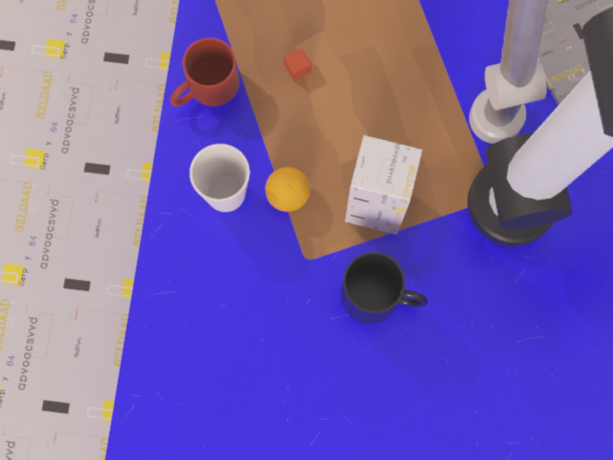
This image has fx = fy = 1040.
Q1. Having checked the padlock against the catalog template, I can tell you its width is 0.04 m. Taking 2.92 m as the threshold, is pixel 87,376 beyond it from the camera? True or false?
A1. False

